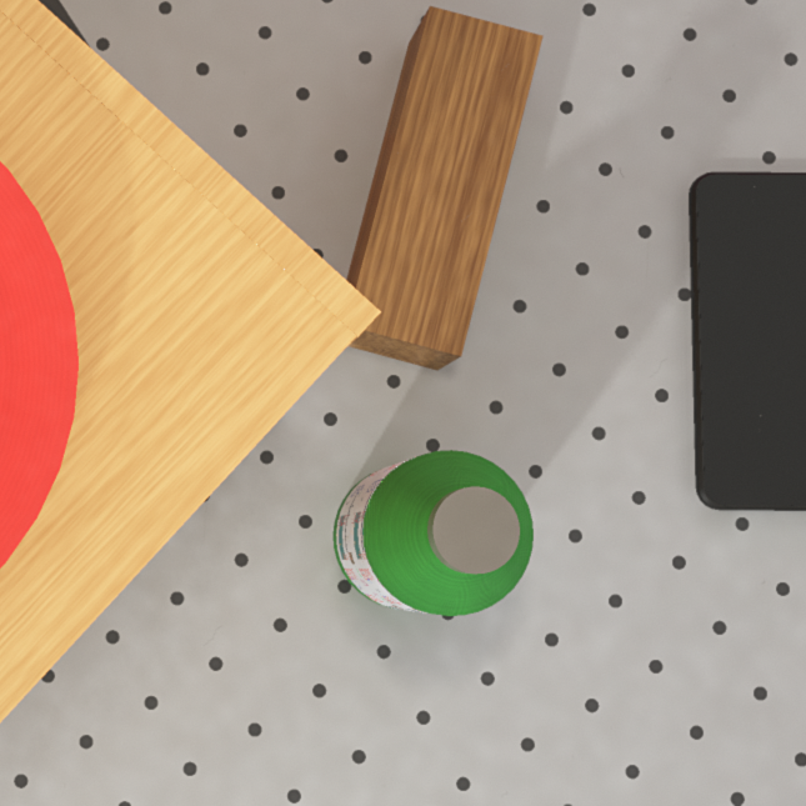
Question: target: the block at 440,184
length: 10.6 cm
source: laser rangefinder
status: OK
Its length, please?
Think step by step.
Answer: True size: about 10.6 cm (from the question)
So the length is 10.6 cm.
